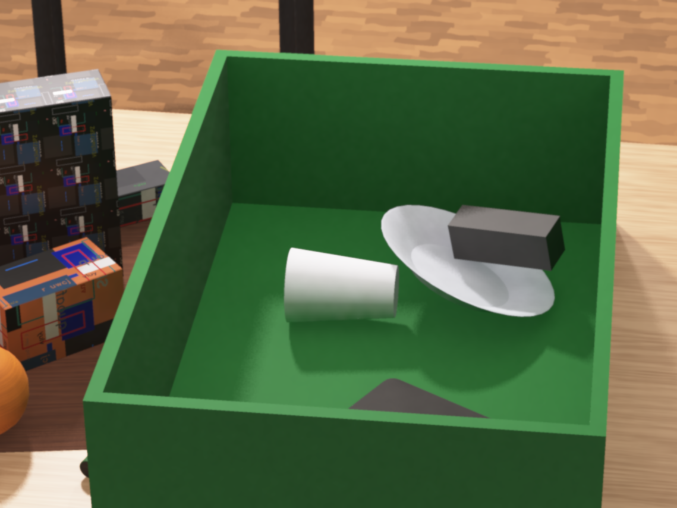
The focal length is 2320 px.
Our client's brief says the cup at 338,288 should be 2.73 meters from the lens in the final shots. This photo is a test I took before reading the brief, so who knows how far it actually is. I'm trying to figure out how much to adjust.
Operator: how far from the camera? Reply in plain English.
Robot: Looks like 2.13 meters.
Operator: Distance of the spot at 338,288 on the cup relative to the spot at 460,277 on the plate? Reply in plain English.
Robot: They're about 0.13 meters apart.
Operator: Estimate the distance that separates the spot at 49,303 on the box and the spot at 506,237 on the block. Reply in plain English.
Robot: The distance is about 0.43 meters.
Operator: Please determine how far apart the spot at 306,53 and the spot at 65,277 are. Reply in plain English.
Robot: Just about 1.35 meters.
